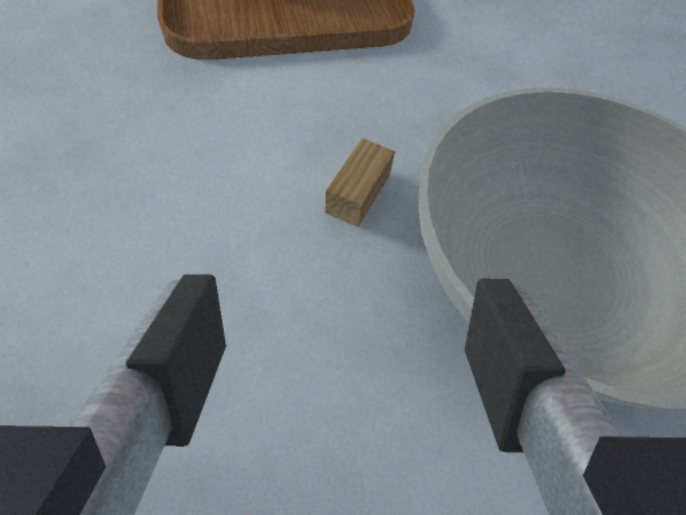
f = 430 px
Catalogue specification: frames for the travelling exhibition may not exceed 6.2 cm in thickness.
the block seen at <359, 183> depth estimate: 19.1 cm
